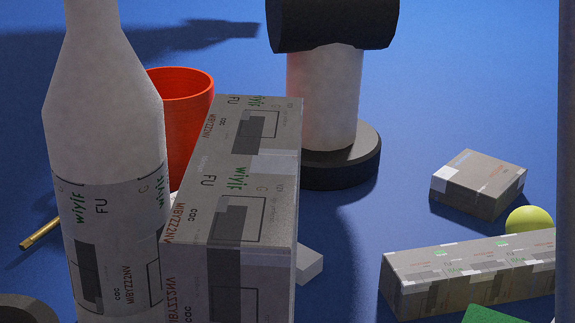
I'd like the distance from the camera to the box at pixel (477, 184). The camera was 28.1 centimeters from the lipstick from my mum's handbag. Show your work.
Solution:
True size ≈ 8.6 cm
Edge pixels: (437, 171), (515, 198)
Apparent size = √((515 - 437)² + (198 - 171)²) = 83 px
Focal length ≈ 650 px
Depth = focal length × true size / apparent size = 650 × 8.6 / 83 = 67.3 cm
